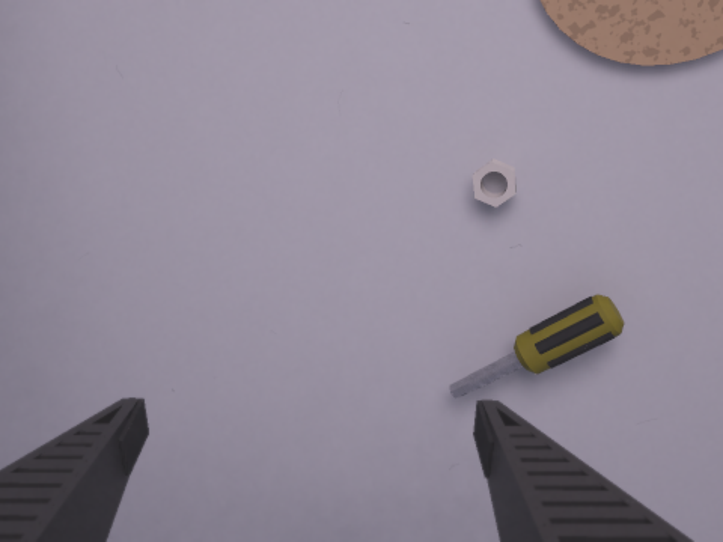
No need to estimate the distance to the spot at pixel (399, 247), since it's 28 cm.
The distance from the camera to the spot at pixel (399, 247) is 28 cm.
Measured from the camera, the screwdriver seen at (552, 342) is 25.4 cm away.
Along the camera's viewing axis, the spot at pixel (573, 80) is 23.9 cm out.
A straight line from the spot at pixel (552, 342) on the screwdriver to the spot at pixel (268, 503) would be 19 cm long.
